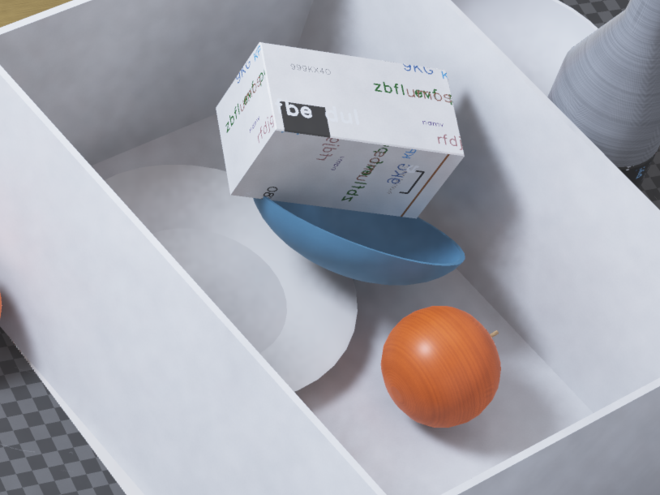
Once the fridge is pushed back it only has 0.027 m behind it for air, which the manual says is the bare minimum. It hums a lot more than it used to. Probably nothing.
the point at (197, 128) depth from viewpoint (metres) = 2.16
